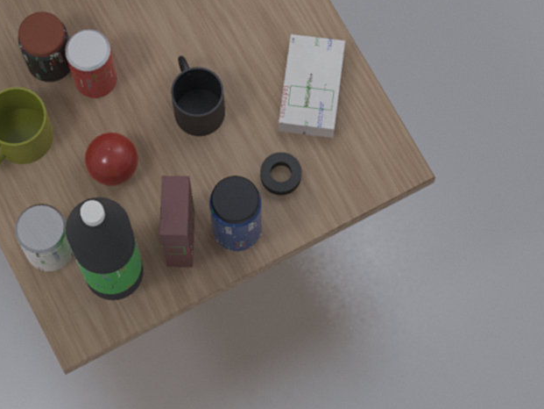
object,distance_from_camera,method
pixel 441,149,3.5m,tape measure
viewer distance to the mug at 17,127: 2.76m.
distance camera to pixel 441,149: 3.5m.
